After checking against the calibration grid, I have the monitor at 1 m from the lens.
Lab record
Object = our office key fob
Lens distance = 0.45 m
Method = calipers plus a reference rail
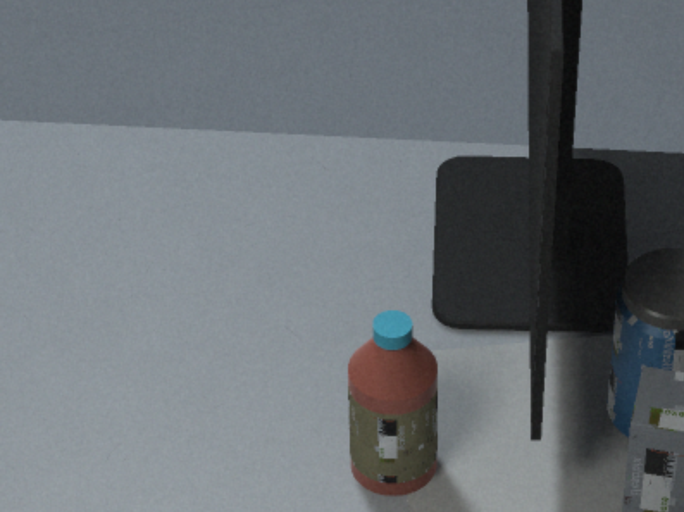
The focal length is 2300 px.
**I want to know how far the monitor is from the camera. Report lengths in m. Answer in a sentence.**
The distance from the camera to the monitor is 1 m.

